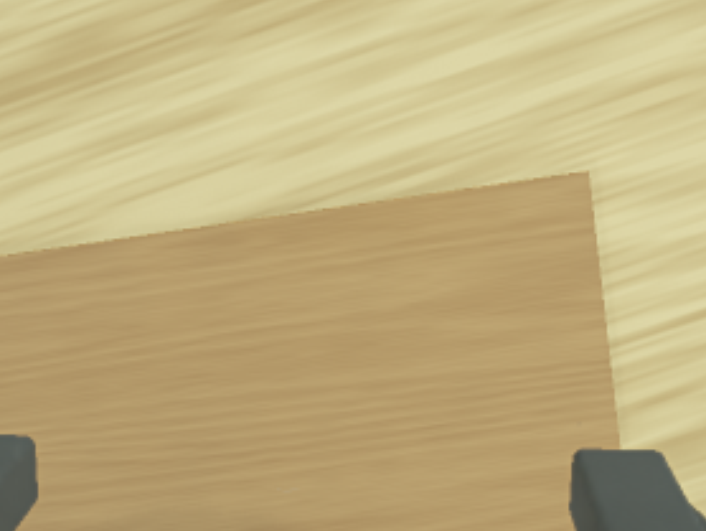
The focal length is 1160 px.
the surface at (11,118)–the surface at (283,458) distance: 11.5 centimetres
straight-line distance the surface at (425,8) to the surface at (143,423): 13.3 centimetres
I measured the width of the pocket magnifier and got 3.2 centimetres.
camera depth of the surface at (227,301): 30.9 centimetres
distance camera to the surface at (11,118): 30.4 centimetres
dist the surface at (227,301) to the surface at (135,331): 2.6 centimetres
